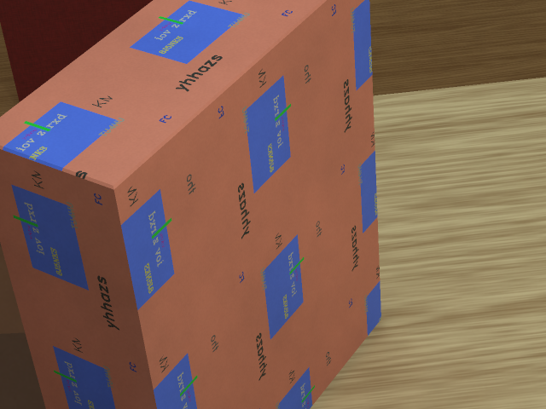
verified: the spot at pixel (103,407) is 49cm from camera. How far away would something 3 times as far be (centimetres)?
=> 147cm
